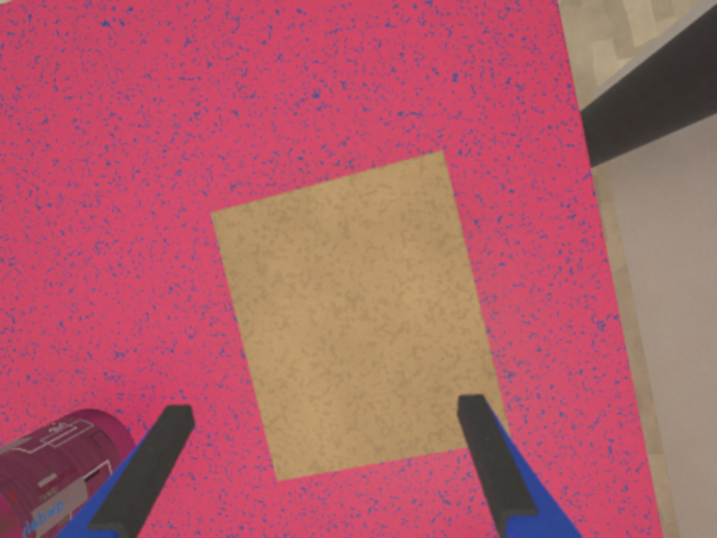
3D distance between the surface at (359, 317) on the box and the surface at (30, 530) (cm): 19.3
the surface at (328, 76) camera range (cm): 24.8
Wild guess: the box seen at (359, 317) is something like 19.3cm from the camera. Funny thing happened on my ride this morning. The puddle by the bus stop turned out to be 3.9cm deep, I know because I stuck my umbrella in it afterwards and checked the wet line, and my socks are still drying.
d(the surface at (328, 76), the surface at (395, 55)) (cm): 4.3
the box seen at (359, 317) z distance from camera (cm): 20.1
